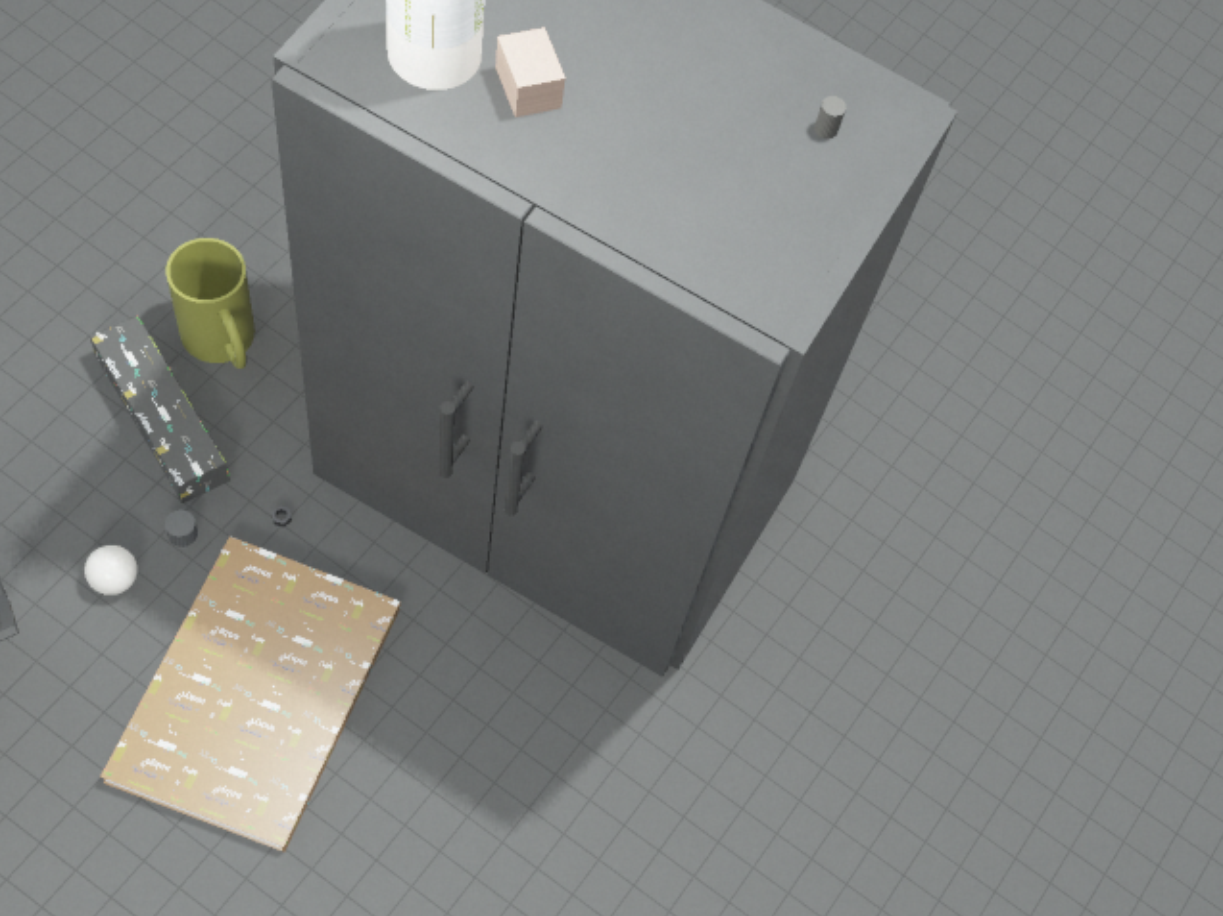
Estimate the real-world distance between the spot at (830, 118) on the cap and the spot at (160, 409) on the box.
0.742 meters

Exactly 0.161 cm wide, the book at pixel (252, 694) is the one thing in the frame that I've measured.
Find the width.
0.161 cm can't be right. It looks like about 0.161 meters.

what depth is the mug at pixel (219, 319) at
1.584 meters

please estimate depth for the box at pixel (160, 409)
1.577 meters

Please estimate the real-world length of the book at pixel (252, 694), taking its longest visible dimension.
0.235 meters

